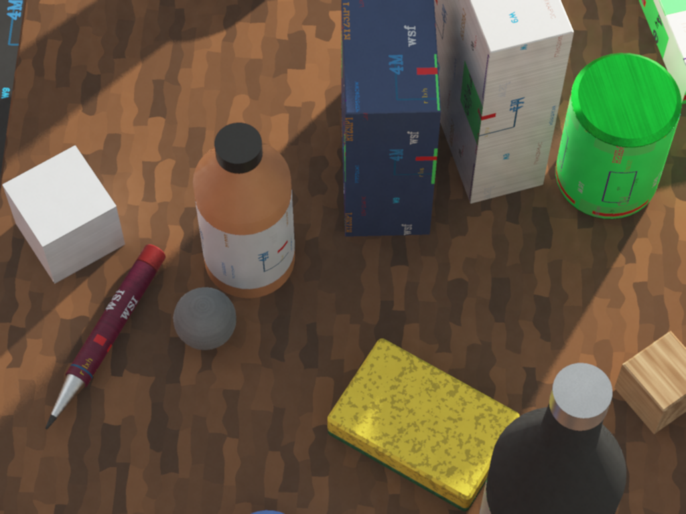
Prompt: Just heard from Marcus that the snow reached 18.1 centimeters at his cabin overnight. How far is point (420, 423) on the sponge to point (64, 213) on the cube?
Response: Approx. 28 centimeters.

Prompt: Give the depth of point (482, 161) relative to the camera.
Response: Approx. 125.4 centimeters.

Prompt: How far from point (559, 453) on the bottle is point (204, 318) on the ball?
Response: Approx. 34.1 centimeters.

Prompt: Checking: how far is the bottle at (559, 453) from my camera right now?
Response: Approx. 95.6 centimeters.

